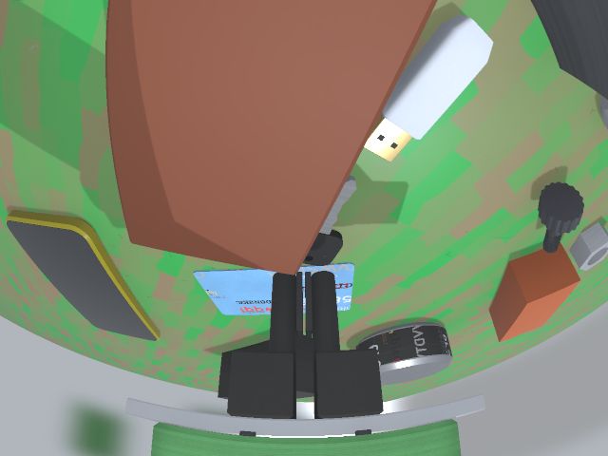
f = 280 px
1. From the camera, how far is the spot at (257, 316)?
18.5 cm
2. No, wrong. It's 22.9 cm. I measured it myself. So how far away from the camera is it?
22.9 cm
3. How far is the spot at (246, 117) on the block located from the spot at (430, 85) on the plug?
6.5 cm
